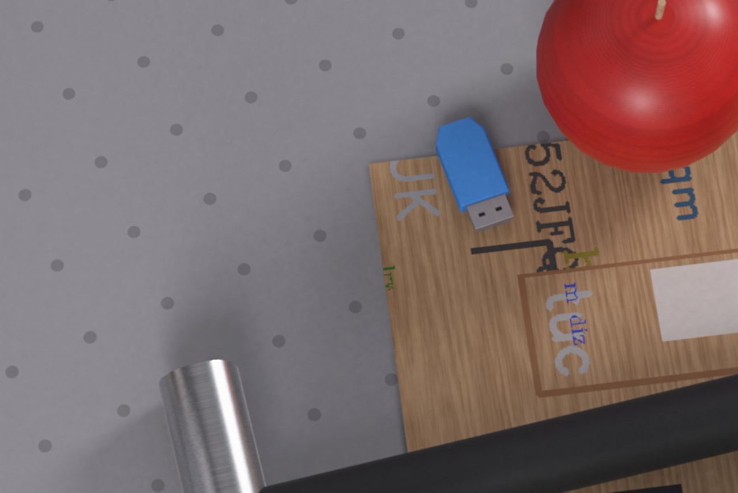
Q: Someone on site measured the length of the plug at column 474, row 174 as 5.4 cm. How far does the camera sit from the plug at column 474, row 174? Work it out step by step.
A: Actual span: about 5.4 cm (from the question)
Edge pixels: (453, 122), (495, 226)
Span in the image = sqrt((495 - 453)^2 + (226 - 122)^2) = 112 px
Focal length: about 2610 px
Distance = focal length * actual span / span in the image = 2610 * 5.4 / 112 = 125.8 cm
